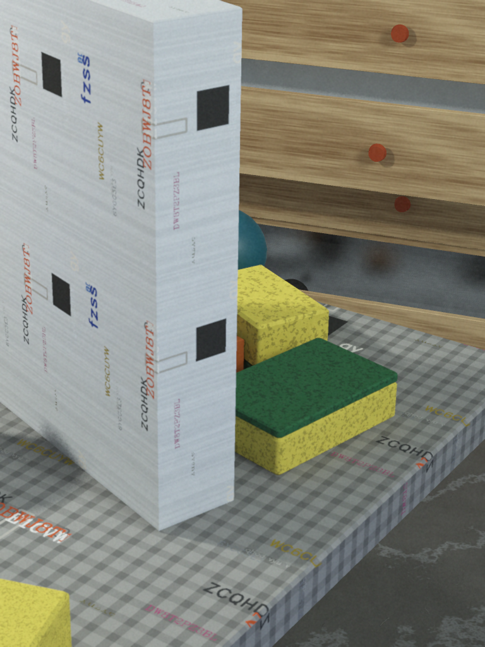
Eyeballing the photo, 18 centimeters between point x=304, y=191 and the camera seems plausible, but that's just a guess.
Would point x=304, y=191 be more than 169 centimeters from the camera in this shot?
Yes.
